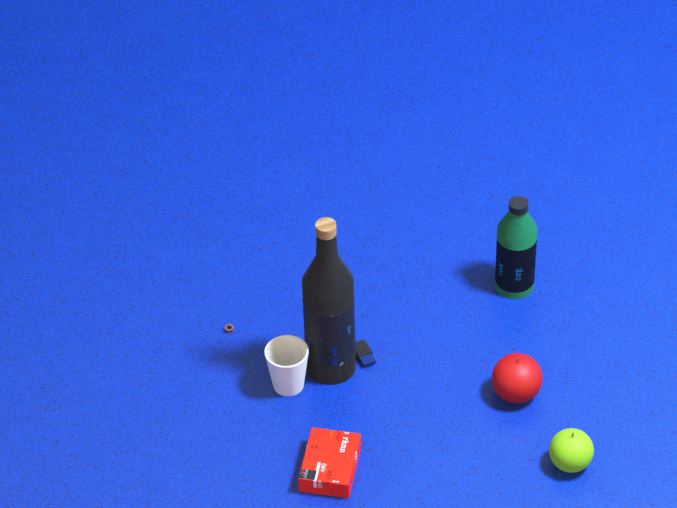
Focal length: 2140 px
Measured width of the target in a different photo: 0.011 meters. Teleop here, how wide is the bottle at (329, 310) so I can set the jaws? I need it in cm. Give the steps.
Distance ≈ 313.0 cm
Edges: (303, 302), (354, 300)
Size in pixels = √((354 − 303)² + (302 − 300)²) = 51 px
True size = distance × size in pixels / focal length = 313.0 × 51 / 2140 = 7.5 cm
